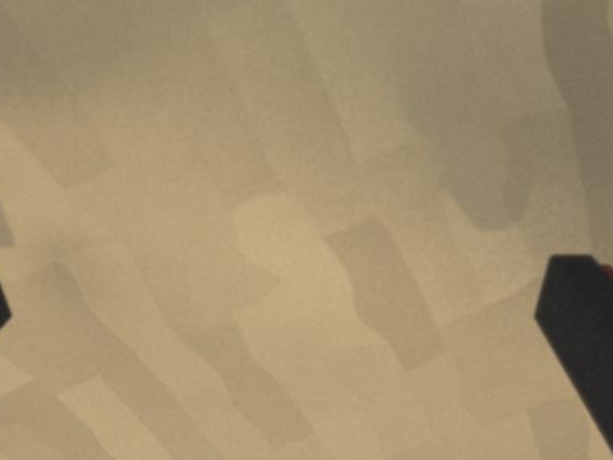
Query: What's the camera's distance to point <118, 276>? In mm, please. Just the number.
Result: 113
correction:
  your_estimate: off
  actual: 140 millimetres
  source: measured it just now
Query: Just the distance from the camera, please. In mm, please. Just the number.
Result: 140
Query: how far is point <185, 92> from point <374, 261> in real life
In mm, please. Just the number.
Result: 67
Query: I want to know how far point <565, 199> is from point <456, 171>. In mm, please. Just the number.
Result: 33
